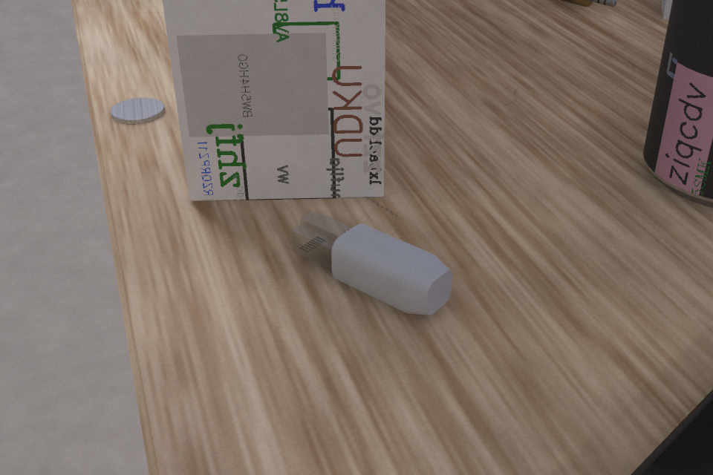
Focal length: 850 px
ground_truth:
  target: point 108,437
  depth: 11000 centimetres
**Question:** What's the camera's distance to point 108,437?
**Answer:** 11000 centimetres can't be right. It looks like about 127.7 centimetres.

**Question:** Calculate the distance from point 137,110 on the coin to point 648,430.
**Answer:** 21.4 centimetres

